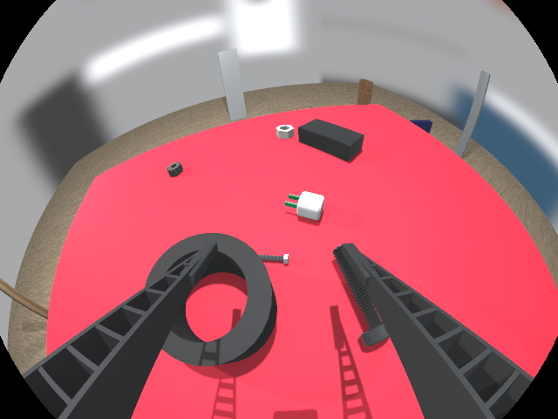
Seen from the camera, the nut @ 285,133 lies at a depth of 14 inches.
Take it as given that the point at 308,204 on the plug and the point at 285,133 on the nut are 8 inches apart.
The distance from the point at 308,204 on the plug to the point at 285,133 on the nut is 8 inches.
